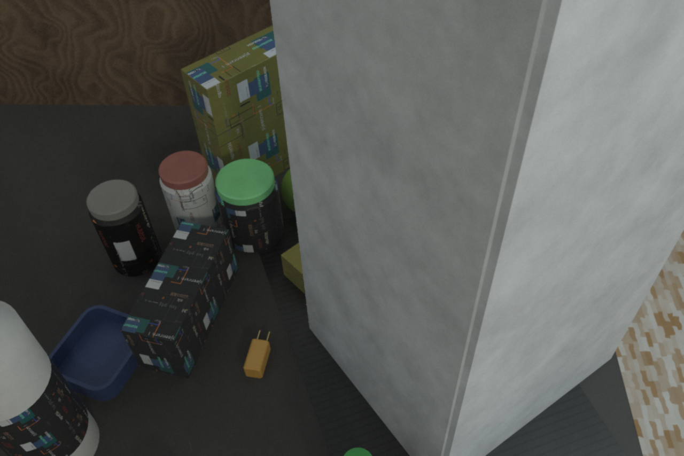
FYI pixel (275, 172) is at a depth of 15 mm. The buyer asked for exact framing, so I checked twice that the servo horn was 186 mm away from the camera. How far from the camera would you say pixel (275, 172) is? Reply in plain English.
It looks closer to 1033 mm, so I'd double-check that 15 mm.
